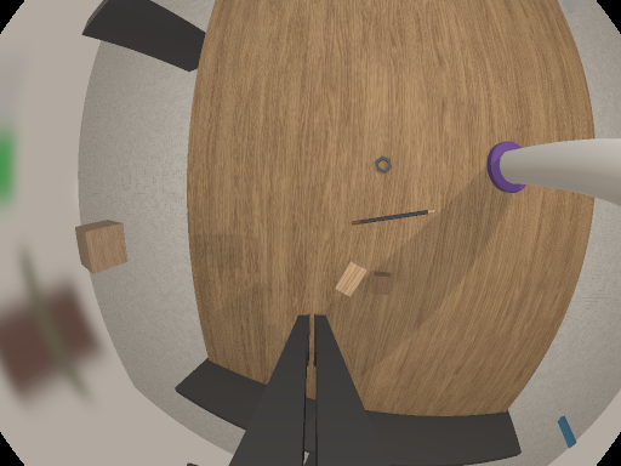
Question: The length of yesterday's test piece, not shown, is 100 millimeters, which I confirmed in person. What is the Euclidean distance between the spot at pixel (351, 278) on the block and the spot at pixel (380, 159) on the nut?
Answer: The Euclidean distance from the spot at pixel (351, 278) on the block to the spot at pixel (380, 159) on the nut measures 211 millimeters.

